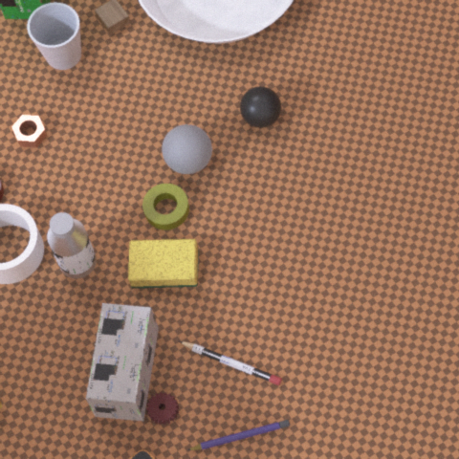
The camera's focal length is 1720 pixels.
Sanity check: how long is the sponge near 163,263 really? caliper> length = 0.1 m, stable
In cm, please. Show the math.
True span ≈ 10.0 cm (your figure)
No estimate is needed, so the answer is 10.0 cm.
